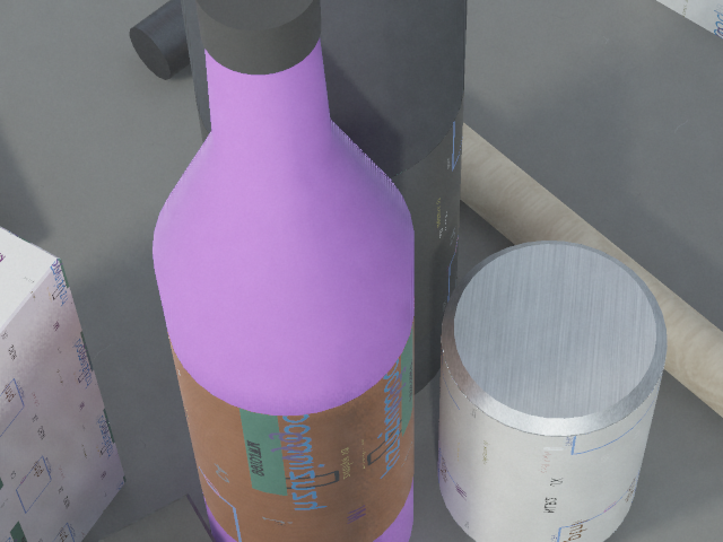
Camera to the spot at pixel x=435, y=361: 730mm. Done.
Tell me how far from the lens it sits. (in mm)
730mm
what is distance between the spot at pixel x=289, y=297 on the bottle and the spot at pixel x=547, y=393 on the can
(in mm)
123mm
